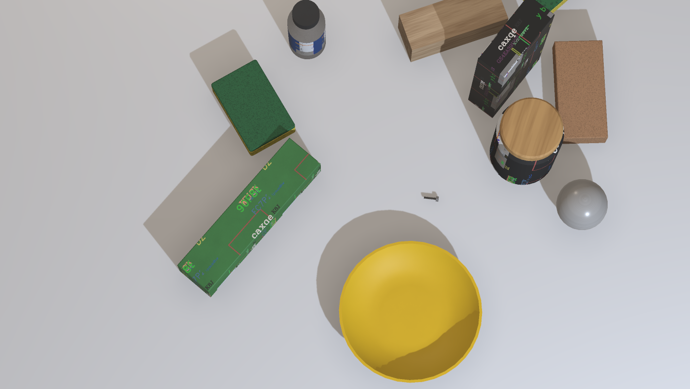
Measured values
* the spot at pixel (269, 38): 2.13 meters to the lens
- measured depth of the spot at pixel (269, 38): 2.13 meters
